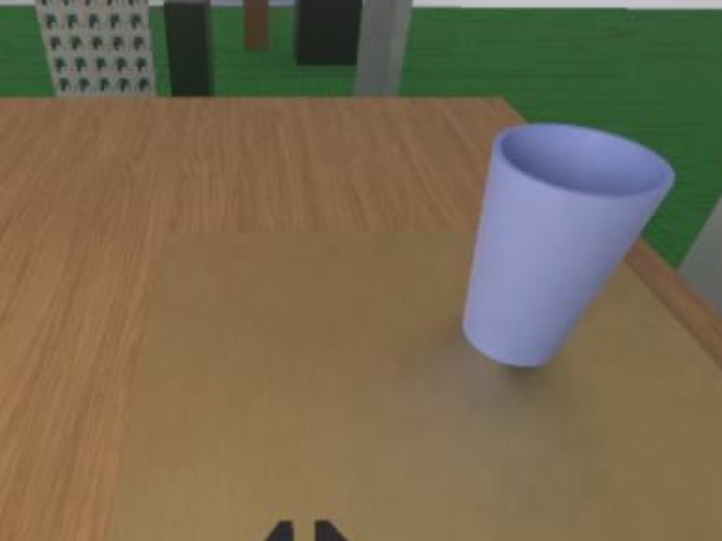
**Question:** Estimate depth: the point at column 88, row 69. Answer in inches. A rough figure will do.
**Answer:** ~84 inches

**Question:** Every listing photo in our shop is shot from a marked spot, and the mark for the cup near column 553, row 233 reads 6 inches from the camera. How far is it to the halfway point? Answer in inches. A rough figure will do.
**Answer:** 3 inches

